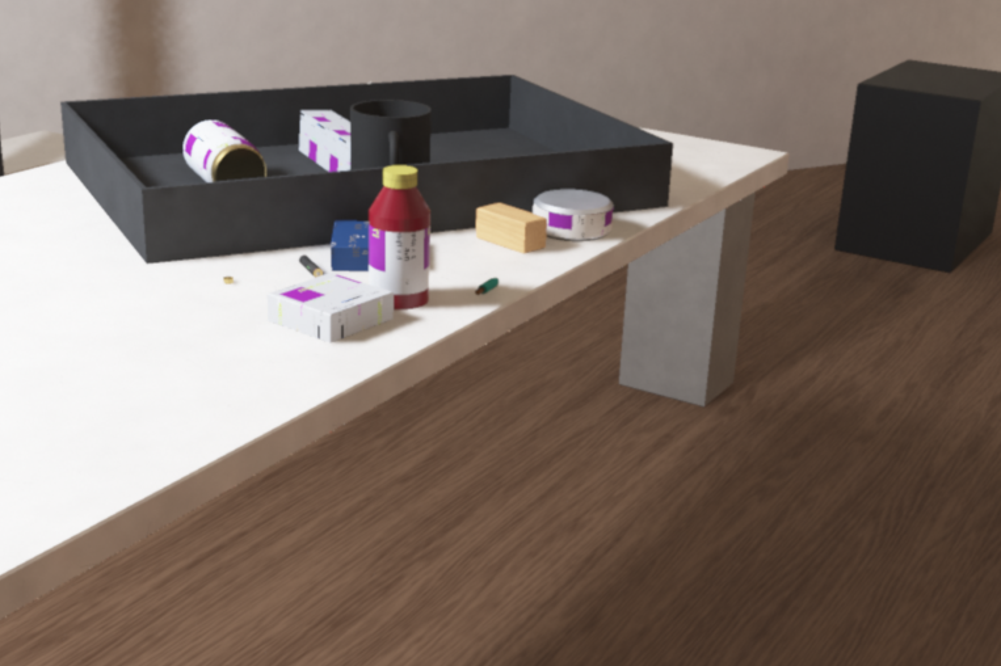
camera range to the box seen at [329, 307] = 1.21 metres
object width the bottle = 0.05 metres
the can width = 0.08 metres
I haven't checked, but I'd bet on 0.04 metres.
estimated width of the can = 0.08 metres
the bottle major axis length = 0.13 metres
